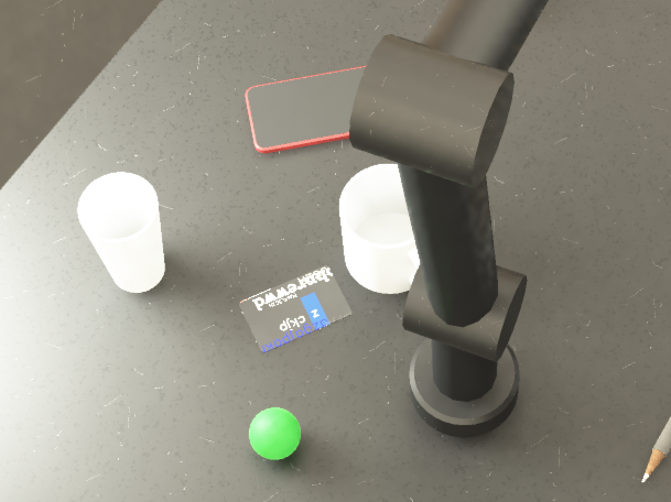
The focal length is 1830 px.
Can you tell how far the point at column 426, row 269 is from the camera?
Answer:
1.28 metres
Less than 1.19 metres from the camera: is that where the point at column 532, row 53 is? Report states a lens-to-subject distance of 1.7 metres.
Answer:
No
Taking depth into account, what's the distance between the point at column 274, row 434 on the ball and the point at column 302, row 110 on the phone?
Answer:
0.33 metres
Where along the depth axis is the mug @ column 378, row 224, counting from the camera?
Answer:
1.62 metres
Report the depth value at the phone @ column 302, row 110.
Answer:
1.67 metres
